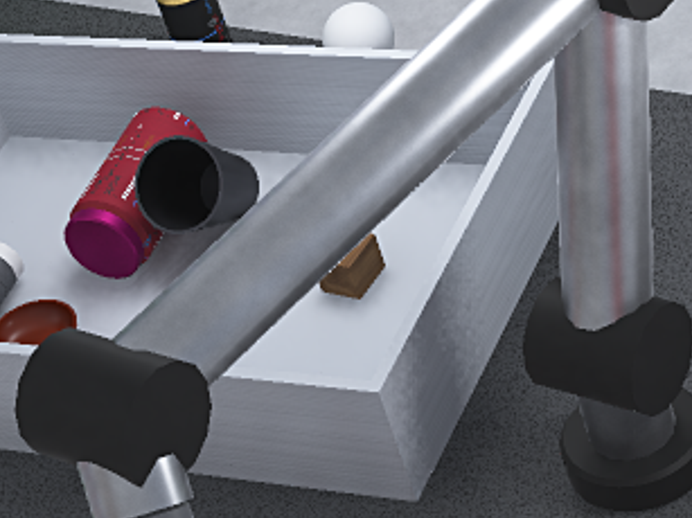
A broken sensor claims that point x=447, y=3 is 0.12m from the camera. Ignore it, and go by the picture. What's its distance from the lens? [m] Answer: 3.94
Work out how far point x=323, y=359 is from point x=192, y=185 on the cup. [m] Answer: 0.25
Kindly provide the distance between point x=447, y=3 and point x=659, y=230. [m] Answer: 1.63
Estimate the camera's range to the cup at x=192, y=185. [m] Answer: 2.5
